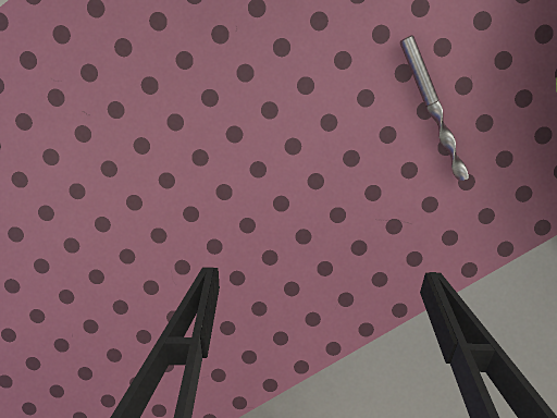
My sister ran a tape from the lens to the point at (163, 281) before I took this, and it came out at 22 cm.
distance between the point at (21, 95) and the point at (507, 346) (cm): 26.7
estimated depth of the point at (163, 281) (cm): 22
